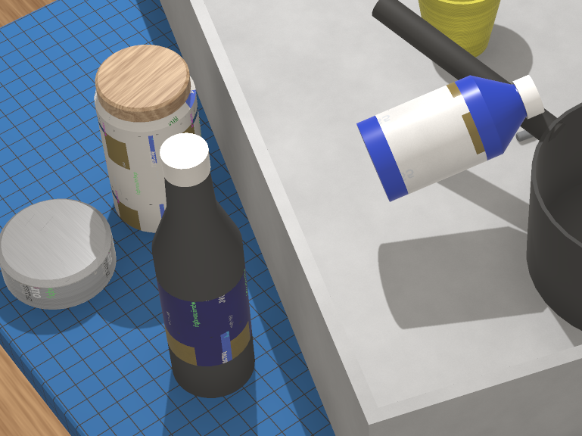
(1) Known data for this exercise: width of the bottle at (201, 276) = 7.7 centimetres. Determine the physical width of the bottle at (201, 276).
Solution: 7.7 centimetres
